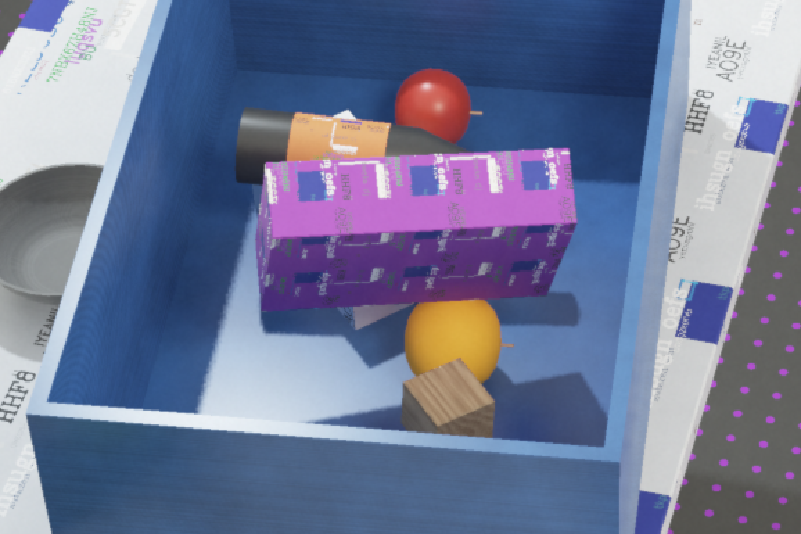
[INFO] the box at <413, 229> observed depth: 6.7 ft
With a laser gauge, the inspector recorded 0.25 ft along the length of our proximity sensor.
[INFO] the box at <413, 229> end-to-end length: 0.8 ft
